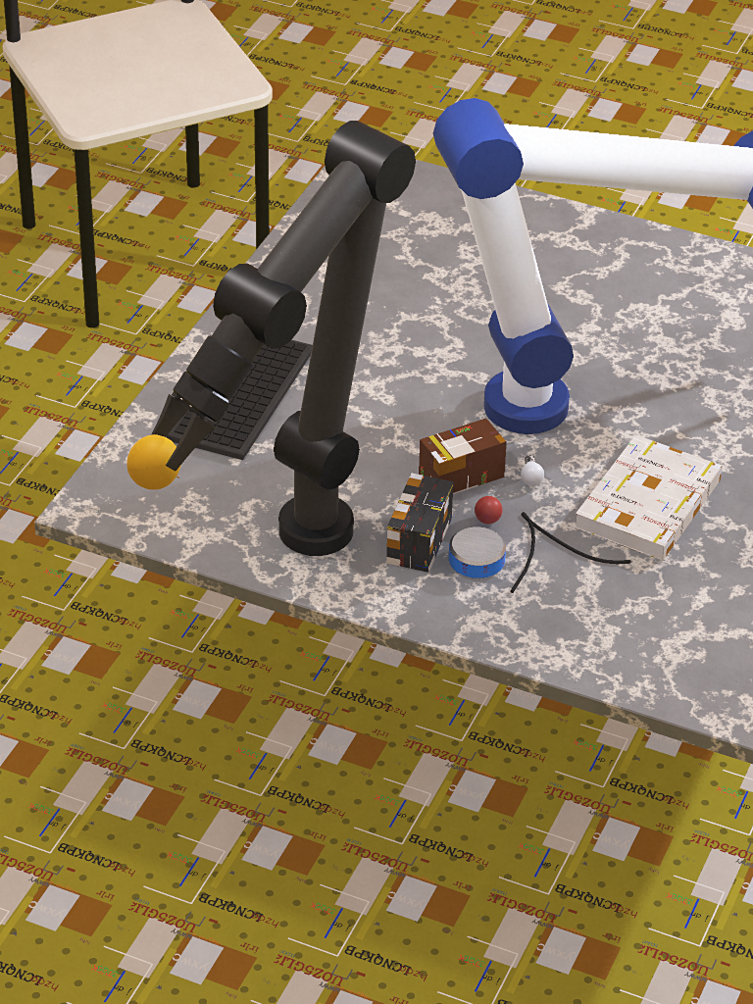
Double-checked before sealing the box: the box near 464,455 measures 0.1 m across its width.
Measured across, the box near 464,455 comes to 0.1 m.
